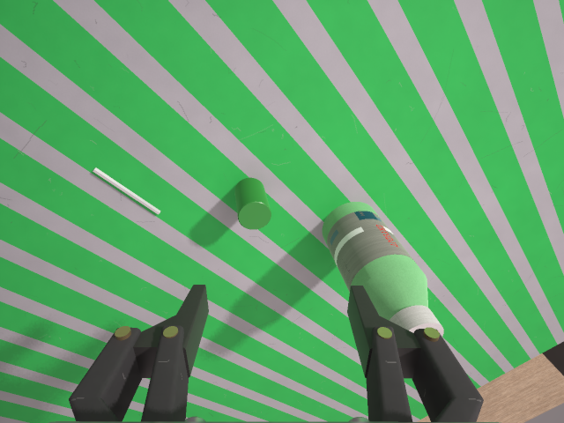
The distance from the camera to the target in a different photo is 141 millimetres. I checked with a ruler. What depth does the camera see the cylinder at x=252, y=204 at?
The distance from the camera to the cylinder at x=252, y=204 is 213 millimetres.
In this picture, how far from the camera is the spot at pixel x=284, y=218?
The camera is separated from the spot at pixel x=284, y=218 by 270 millimetres.
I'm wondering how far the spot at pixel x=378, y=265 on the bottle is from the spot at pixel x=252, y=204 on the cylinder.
The spot at pixel x=252, y=204 on the cylinder and the spot at pixel x=378, y=265 on the bottle are 93 millimetres apart.
